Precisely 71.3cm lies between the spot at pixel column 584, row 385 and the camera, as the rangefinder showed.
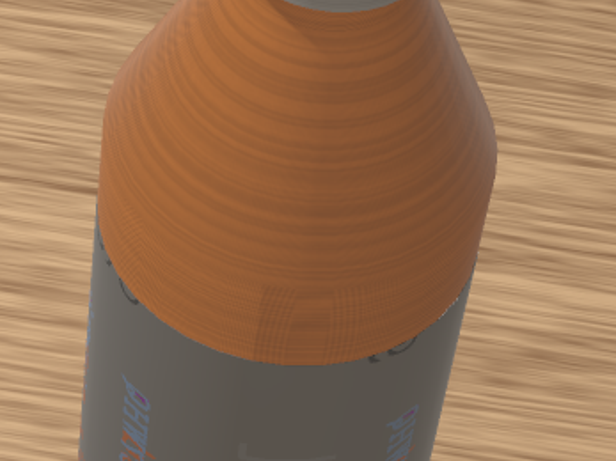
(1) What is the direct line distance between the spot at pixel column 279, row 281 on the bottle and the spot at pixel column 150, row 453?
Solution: Approx. 6.8cm
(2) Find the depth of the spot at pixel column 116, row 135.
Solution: Approx. 53.7cm
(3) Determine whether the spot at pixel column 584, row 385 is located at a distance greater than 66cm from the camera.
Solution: Yes
